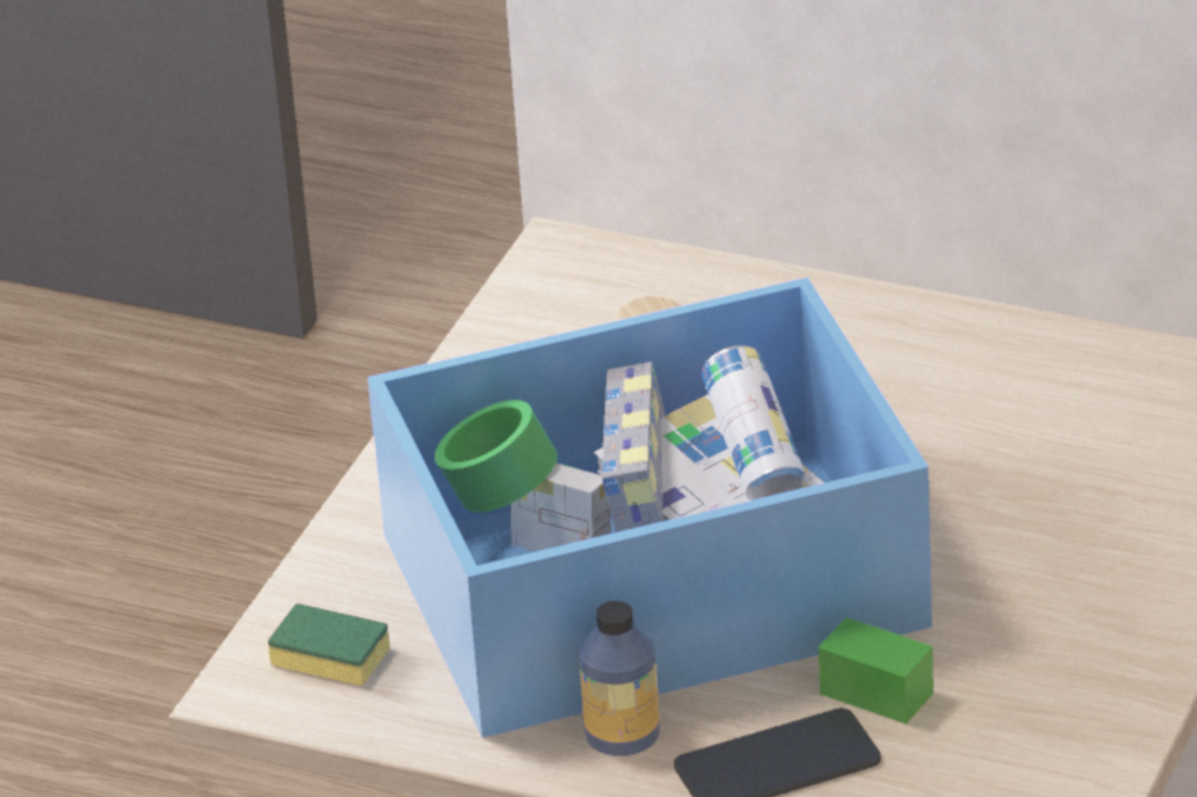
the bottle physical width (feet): 0.2
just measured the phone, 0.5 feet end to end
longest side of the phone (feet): 0.5
